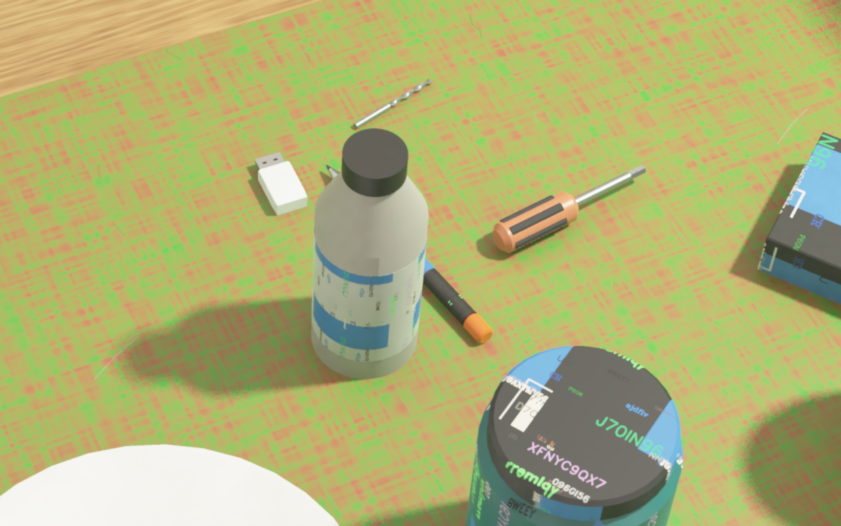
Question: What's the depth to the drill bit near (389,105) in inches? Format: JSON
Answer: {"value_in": 47.4}

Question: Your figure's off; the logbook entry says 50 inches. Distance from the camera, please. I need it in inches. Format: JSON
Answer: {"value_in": 50}

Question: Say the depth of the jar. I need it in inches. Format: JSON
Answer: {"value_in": 38.8}

